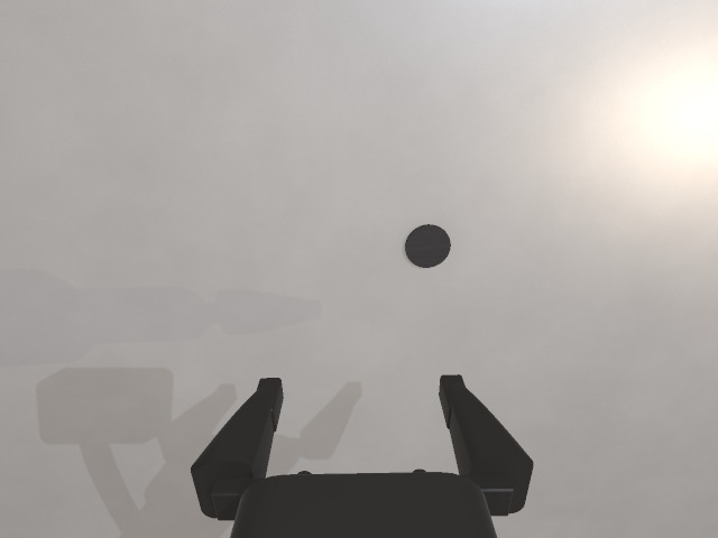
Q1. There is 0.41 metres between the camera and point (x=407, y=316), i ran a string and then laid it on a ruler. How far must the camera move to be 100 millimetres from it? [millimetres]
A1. It works out to 310 millimetres.

